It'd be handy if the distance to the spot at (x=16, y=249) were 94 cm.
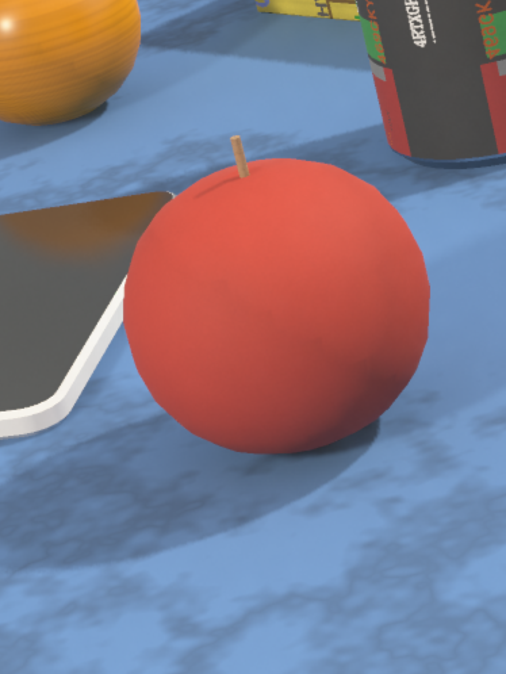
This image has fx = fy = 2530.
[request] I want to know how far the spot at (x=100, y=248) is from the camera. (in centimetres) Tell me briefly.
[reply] Seen from the camera, the spot at (x=100, y=248) lies at a depth of 78.3 centimetres.
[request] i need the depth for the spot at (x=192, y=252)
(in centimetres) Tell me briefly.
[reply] The camera sees the spot at (x=192, y=252) at a depth of 60.5 centimetres.
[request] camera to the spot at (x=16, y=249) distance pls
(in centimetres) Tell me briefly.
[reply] The camera sees the spot at (x=16, y=249) at a depth of 80 centimetres.
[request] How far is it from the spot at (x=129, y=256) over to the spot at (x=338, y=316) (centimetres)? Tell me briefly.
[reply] From the spot at (x=129, y=256) to the spot at (x=338, y=316) it is 18.3 centimetres.
